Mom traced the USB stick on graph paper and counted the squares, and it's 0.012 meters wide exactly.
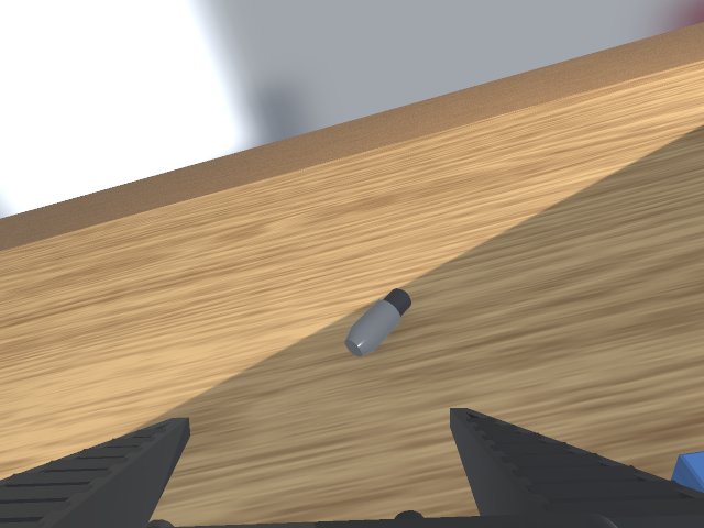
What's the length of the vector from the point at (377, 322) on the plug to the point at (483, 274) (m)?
0.07 meters
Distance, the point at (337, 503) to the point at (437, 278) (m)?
0.13 meters
